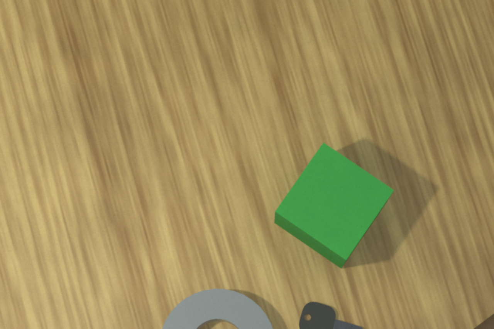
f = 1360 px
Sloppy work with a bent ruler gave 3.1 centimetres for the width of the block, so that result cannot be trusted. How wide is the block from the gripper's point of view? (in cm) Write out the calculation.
Depth ≈ 76.0 cm
Endpoints: (296, 180), (367, 229)
Size in the image = √((367 - 296)² + (229 - 180)²) = 86 px
Real size = depth × size in the image / focal length = 76.0 × 86 / 1360 = 4.8 cm
